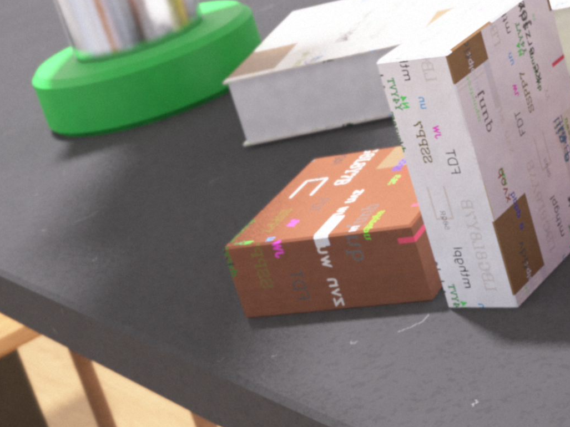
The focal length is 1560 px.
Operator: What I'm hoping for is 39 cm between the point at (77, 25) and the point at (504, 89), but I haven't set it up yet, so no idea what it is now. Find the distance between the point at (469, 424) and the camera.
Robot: 42.7 cm
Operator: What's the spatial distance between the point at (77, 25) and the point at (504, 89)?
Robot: 43.7 cm
